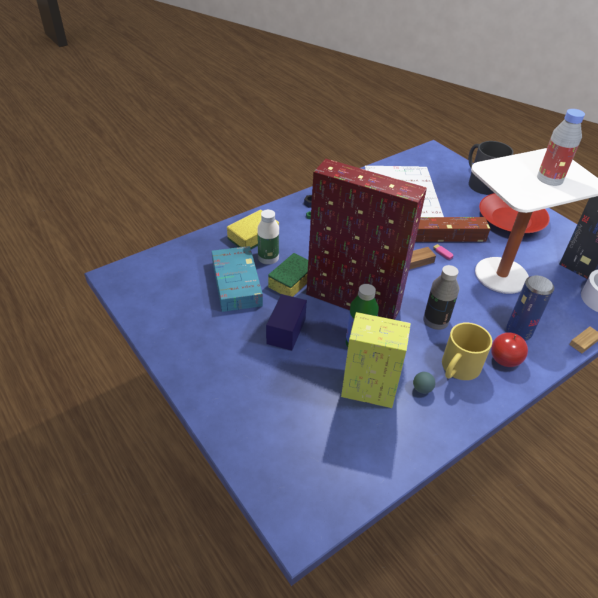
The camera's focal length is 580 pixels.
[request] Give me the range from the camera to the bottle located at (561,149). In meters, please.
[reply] approximately 1.046 m
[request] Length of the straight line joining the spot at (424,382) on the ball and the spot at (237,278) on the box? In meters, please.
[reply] approximately 0.44 m
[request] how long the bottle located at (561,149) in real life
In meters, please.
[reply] approximately 0.141 m
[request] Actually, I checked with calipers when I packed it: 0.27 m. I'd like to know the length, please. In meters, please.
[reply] 0.27 m
